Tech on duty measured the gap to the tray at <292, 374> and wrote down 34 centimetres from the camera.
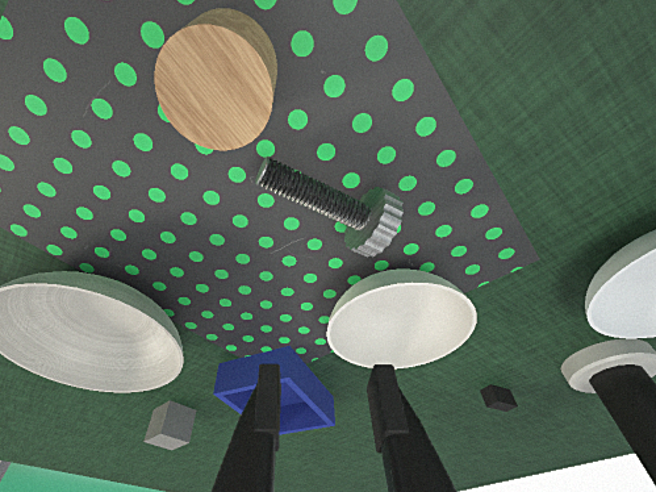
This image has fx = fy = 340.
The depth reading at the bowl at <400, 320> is 33 centimetres.
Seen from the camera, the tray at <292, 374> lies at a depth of 34 centimetres.
